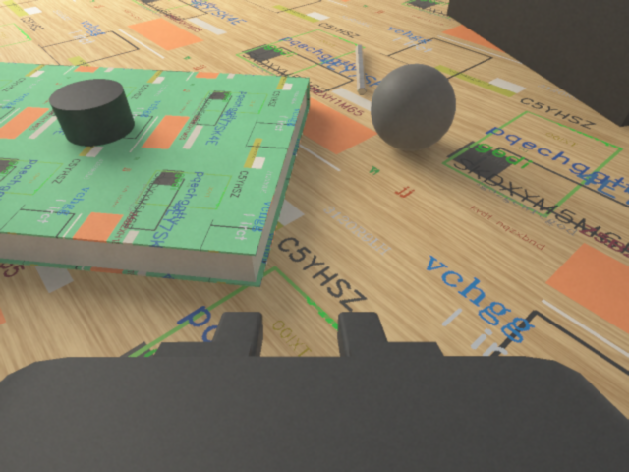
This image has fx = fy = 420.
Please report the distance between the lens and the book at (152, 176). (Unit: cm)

It's about 18 cm away.

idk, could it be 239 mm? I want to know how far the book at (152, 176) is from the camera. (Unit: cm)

18 cm or so.

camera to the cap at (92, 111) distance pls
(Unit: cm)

Roughly 18.6 cm from the viewpoint.

